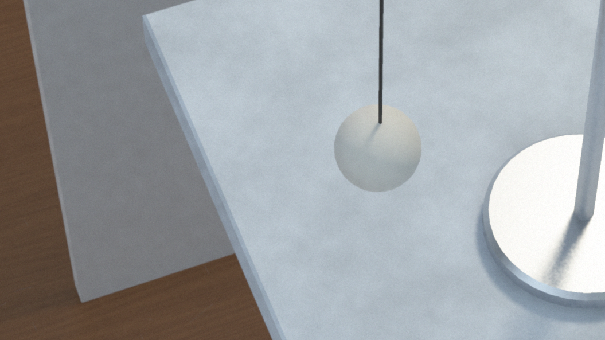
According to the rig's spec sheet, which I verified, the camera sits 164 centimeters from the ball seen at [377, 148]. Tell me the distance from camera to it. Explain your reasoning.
Depth = 164.0 cm (your figure)
Answer: 164.0 cm
